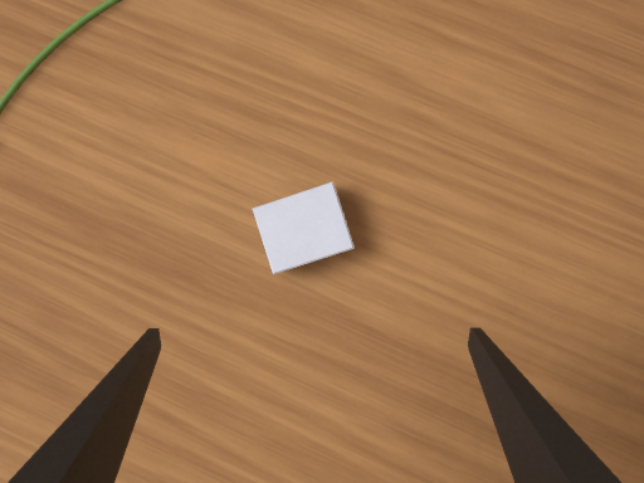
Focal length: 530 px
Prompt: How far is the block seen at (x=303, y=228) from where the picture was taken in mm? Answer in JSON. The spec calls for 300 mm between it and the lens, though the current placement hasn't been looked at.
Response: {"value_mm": 259}

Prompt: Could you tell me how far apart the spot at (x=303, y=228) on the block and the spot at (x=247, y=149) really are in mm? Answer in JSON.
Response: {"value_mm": 59}

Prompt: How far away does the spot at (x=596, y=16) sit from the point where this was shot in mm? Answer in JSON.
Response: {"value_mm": 271}

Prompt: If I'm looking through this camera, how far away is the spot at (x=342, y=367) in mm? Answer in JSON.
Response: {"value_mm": 279}

